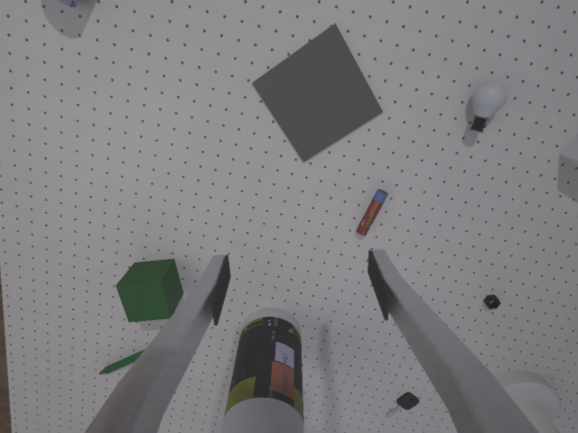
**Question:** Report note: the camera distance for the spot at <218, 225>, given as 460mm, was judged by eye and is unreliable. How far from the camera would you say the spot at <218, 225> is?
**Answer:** 337mm

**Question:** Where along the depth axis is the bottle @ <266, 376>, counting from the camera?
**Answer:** 290mm

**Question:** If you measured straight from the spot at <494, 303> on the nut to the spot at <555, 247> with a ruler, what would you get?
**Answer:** 78mm

